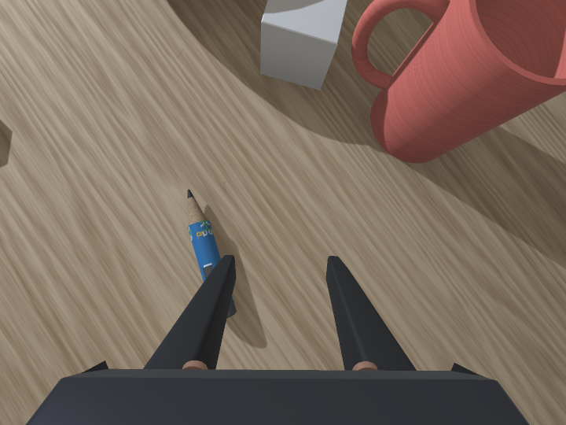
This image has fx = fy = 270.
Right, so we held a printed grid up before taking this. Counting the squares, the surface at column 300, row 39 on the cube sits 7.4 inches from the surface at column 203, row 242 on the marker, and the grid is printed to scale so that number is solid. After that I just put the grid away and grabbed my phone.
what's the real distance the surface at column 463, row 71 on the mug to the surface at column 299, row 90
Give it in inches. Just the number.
6
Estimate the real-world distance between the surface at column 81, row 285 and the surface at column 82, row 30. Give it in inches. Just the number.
9.7
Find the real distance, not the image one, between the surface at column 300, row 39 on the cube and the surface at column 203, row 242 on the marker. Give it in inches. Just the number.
7.4
